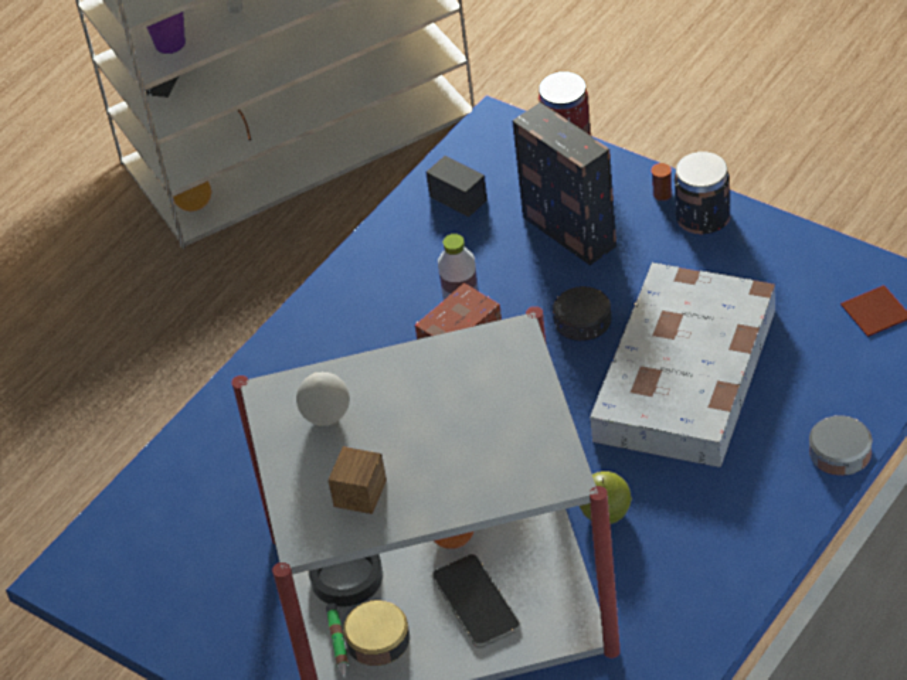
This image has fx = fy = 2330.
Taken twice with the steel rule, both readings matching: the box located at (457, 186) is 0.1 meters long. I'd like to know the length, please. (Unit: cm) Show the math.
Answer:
Actual size = 10.0 cm, as given
There's nothing to calculate: the length is 10.0 cm.
